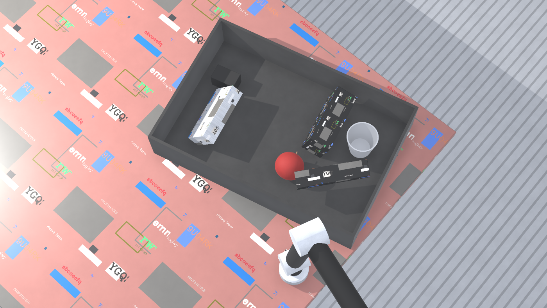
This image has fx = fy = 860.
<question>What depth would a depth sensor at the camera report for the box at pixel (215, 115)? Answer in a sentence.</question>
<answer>I'd estimate 2.31 meters.</answer>
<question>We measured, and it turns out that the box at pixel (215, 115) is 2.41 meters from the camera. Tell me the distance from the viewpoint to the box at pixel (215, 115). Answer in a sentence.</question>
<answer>That's 2.41 meters.</answer>
